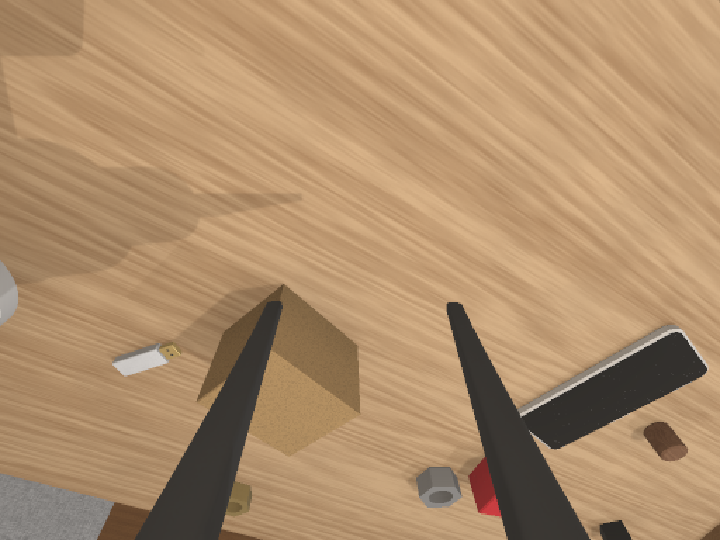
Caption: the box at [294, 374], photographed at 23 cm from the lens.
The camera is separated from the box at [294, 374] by 23 cm.
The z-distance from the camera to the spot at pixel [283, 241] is 26 cm.
